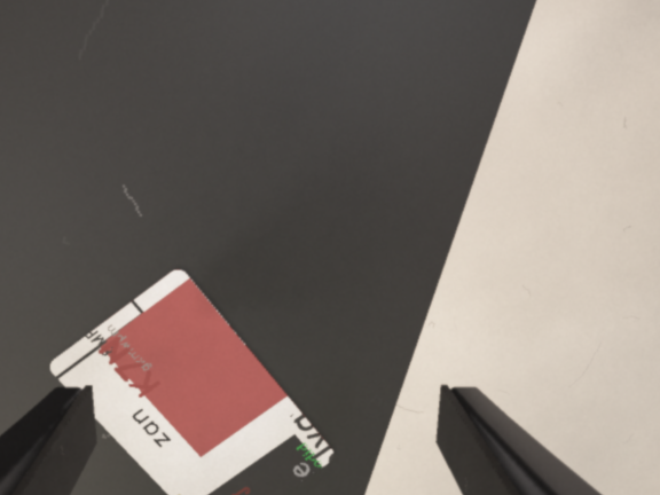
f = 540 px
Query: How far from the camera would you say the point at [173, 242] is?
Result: 16.2 centimetres.
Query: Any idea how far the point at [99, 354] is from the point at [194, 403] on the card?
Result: 3.5 centimetres.
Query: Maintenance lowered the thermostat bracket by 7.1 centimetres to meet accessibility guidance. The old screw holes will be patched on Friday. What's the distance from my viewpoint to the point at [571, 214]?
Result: 18.2 centimetres.
